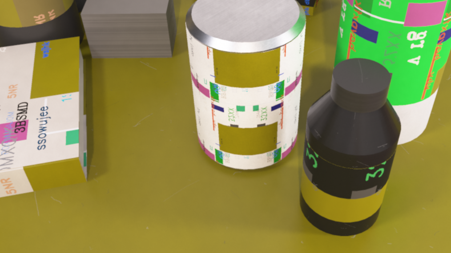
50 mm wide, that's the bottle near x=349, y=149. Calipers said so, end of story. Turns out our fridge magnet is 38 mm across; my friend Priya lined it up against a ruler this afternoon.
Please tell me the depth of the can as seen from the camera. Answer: Roughly 309 mm.
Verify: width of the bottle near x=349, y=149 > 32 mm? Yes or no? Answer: Yes.
